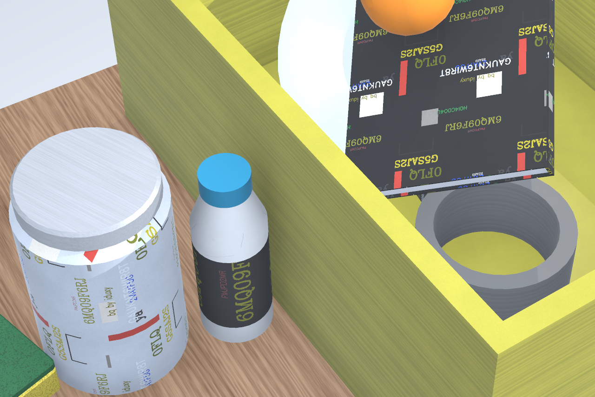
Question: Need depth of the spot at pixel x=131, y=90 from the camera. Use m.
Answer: About 0.954 metres.

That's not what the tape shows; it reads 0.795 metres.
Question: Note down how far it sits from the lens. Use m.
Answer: Based on your figure, 0.795 metres.

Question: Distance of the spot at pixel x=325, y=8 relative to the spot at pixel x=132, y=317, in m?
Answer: 0.232 metres

